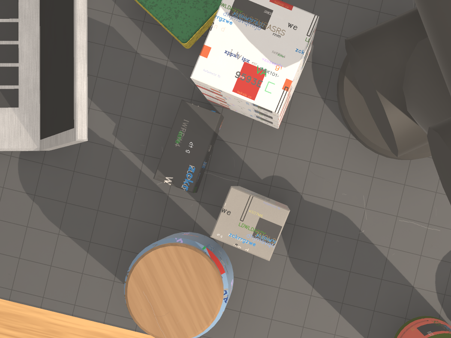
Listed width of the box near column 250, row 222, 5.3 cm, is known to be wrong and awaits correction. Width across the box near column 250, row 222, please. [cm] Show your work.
Depth ≈ 74.7 cm
Edge pixels: (221, 210), (280, 234)
Span in the image = √((280 - 221)² + (234 - 210)²) = 64 px
Focal length ≈ 1080 px
True span = depth × span in the image / focal length = 74.7 × 64 / 1080 = 4.4 cm
